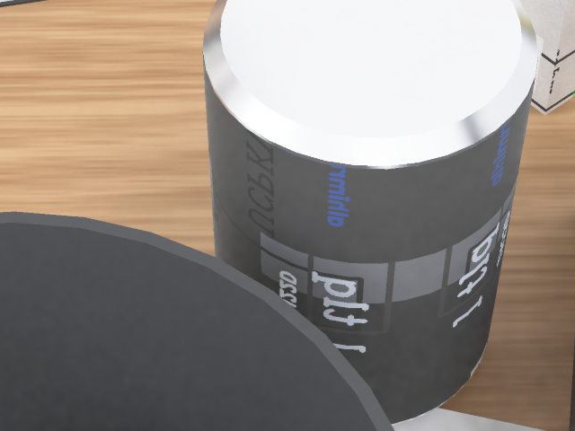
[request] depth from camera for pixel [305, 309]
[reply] ~343 mm
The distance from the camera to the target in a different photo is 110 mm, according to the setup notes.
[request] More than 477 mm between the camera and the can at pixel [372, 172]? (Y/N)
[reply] N
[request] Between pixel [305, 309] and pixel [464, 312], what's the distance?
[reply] ~41 mm
